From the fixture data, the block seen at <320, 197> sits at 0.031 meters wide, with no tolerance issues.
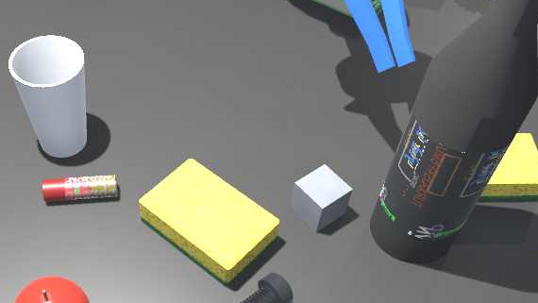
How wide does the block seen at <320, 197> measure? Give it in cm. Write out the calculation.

Physical size = 3.1 cm (your figure)
So the width is 3.1 cm.
